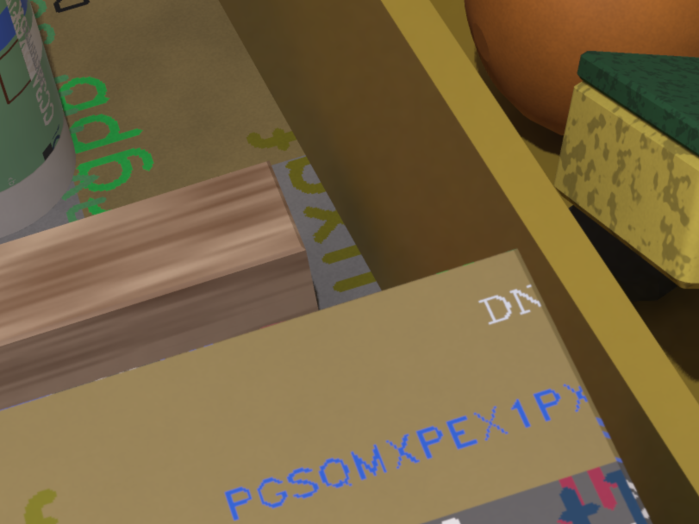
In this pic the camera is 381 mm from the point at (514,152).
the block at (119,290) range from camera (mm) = 493
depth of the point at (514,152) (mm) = 381
